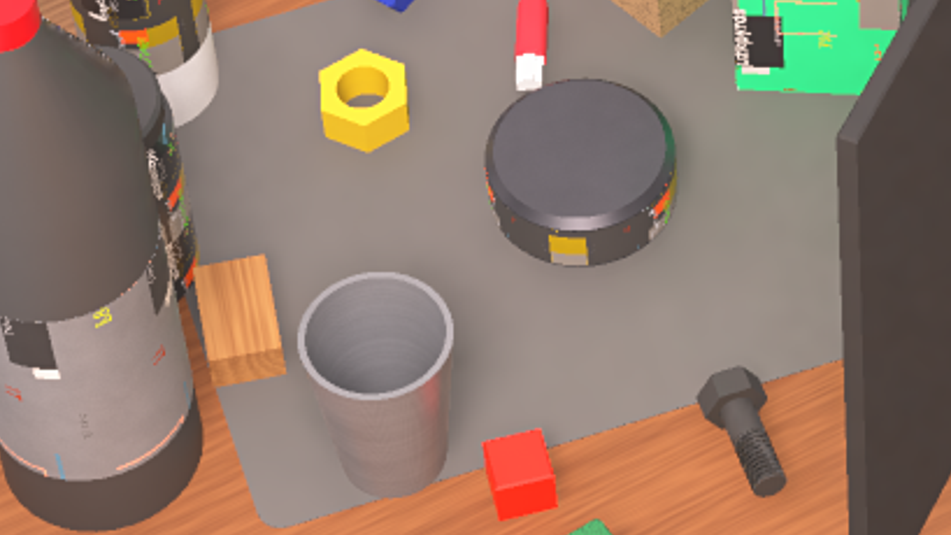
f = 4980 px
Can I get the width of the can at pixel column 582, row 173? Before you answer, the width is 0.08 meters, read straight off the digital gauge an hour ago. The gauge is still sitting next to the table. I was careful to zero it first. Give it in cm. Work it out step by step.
Physical size ~ 8.0 cm (from the question)
There's nothing to calculate: the width is 8.0 cm.
